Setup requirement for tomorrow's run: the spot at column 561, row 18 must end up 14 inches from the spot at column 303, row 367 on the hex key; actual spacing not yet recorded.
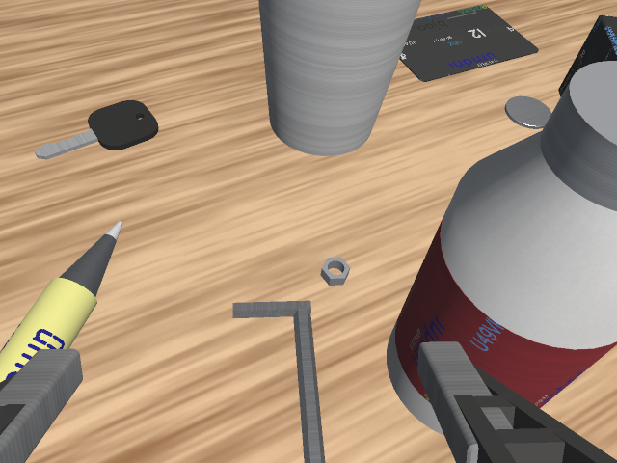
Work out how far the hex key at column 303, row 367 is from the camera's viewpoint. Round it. 7 inches
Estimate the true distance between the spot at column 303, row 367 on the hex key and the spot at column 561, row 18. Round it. 12 inches
